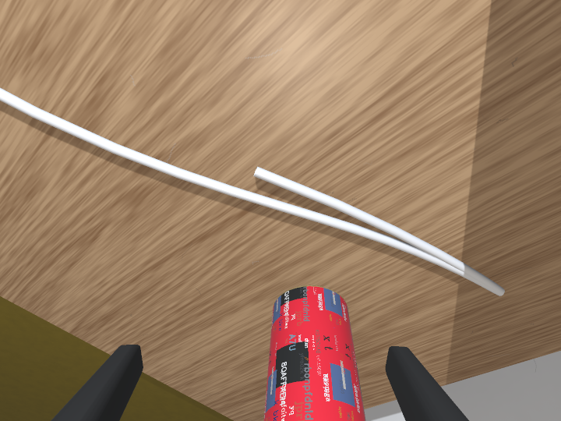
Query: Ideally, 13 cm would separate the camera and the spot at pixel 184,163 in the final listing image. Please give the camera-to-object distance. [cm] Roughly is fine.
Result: 20 cm
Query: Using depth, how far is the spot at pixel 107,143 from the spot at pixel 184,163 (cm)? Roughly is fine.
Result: 5 cm
